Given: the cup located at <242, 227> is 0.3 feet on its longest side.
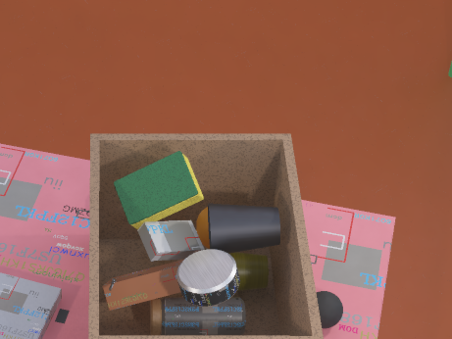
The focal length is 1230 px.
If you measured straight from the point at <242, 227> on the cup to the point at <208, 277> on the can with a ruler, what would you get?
0.3 feet

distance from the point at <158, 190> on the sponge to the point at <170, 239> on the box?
0.2 feet

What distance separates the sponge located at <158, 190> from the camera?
5.3 feet

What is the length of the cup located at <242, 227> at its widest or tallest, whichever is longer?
0.3 feet

